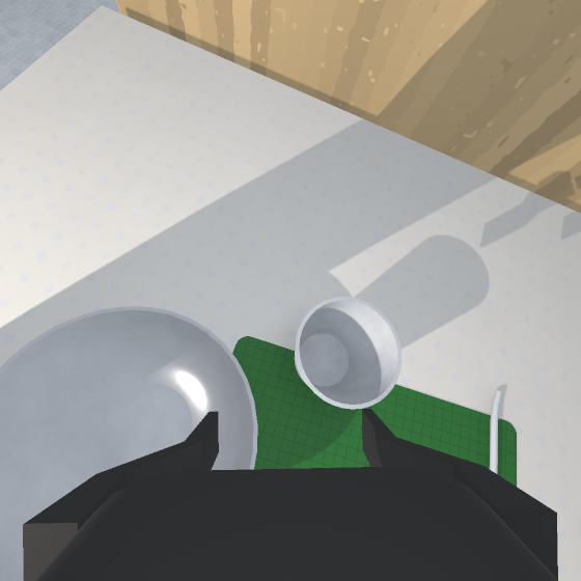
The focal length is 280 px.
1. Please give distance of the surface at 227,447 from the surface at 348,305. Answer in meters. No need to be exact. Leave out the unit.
0.15
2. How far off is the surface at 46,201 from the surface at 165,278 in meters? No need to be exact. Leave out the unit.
0.15
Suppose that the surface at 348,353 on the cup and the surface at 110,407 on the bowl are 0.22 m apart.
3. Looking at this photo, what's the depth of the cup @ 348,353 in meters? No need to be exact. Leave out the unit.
0.29
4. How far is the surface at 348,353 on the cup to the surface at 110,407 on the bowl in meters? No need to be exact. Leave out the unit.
0.22
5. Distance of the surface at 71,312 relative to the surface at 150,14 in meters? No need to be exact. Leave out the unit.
0.47
